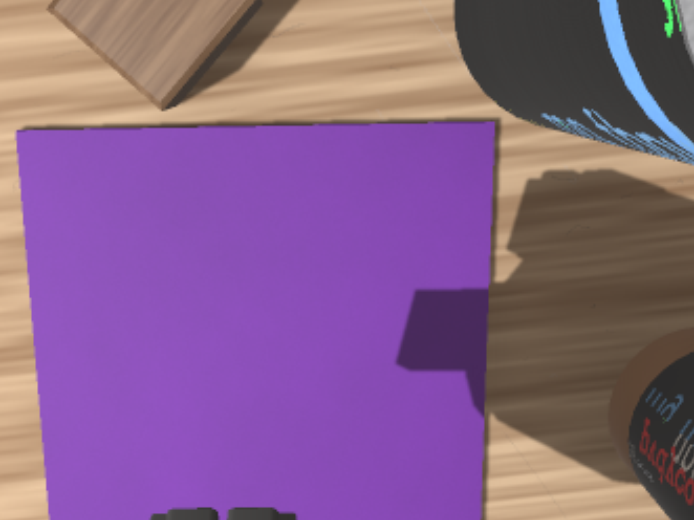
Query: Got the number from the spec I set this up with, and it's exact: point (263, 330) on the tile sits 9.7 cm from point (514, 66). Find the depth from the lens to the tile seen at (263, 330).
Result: roughly 24.4 cm
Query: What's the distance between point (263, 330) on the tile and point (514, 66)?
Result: 9.7 cm
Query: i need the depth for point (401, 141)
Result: roughly 23.7 cm
